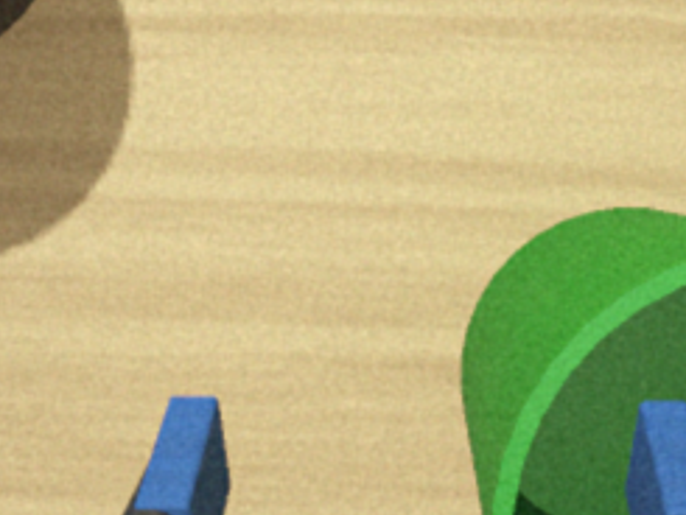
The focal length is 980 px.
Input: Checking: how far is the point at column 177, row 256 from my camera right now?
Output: 25.5 centimeters
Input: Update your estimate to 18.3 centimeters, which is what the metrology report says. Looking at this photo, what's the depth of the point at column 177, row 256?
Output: 18.3 centimeters
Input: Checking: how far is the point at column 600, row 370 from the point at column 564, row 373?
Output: 8 centimeters
